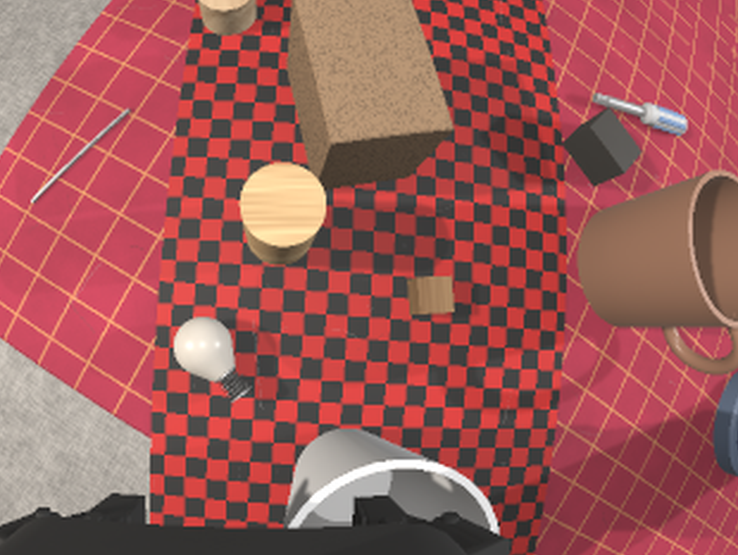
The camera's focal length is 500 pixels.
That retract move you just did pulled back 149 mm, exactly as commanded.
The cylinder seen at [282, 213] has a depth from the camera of 204 mm.
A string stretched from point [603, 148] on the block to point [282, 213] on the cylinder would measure 204 mm.
